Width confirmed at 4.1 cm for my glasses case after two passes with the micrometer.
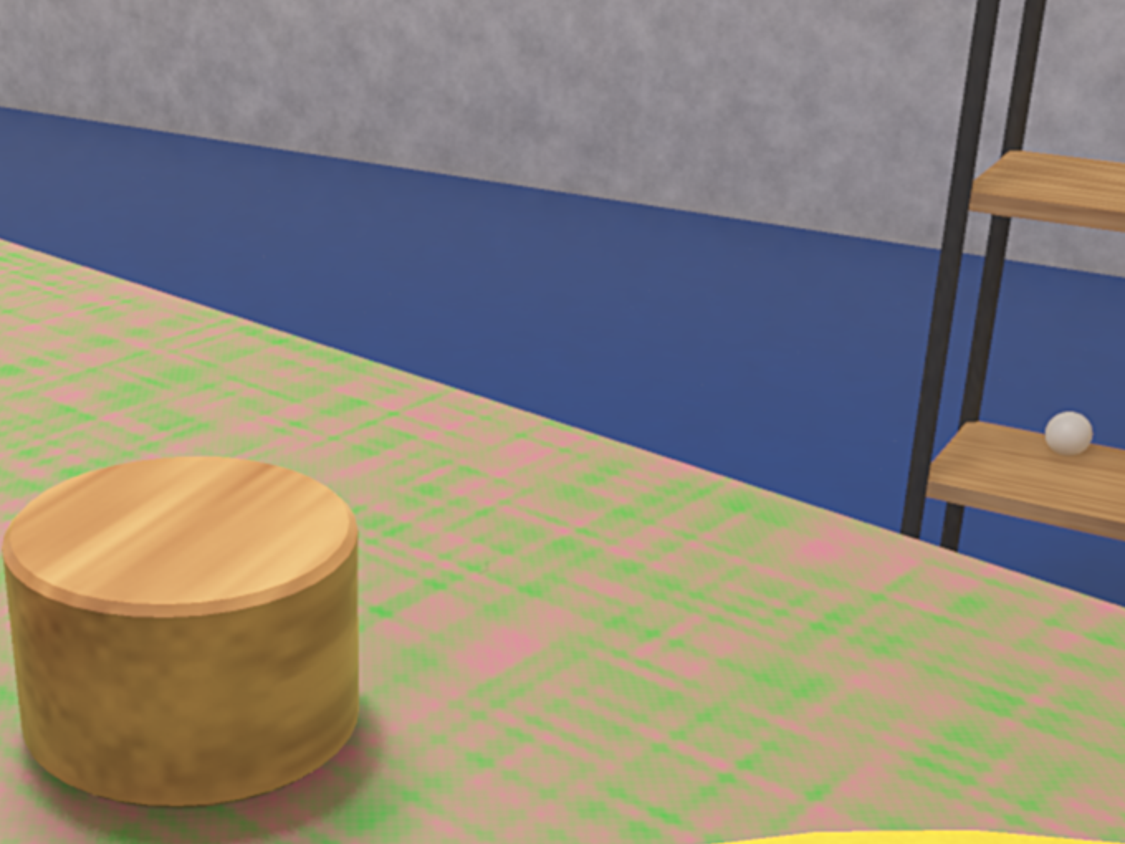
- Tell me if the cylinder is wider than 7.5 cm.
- no
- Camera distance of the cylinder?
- About 23.5 cm.
